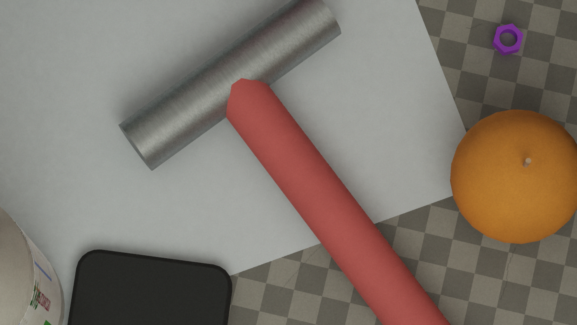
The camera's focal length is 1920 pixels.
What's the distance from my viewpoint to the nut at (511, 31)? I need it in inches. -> 35.9 in
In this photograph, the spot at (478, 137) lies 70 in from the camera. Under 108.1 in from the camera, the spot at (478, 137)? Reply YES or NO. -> YES
